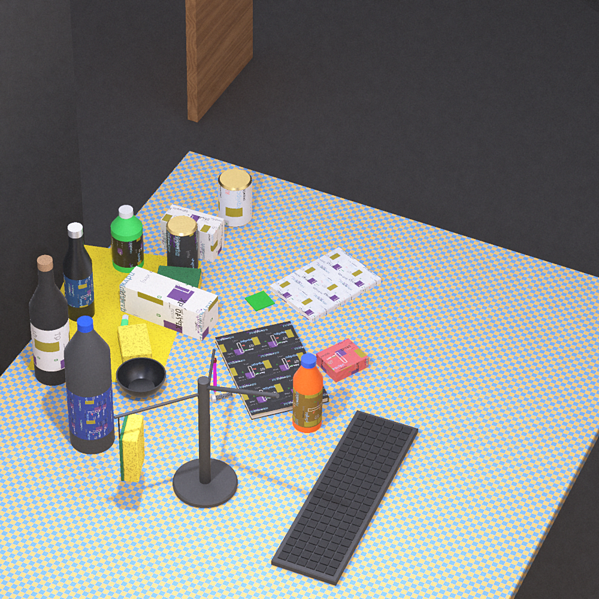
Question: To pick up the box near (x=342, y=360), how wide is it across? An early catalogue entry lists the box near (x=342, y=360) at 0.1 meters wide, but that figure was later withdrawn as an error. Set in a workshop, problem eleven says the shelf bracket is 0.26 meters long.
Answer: About 0.09 meters across.

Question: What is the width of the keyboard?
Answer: I'd estimate 0.13 meters.

